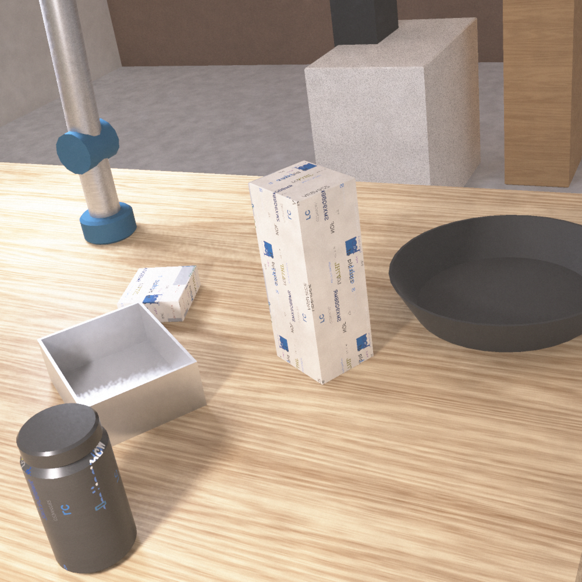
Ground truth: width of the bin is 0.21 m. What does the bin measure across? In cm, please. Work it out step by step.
Actual span = 21.0 cm, as given
Answer: 21.0 cm
